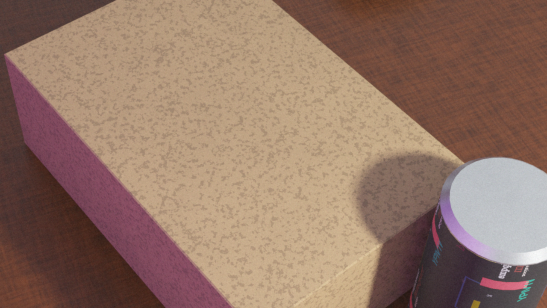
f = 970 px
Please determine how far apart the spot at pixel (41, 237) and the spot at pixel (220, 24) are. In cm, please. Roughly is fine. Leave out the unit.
17
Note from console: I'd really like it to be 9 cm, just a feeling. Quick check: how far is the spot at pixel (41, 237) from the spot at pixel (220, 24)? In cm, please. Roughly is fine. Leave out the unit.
17
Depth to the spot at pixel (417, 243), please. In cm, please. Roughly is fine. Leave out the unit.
54
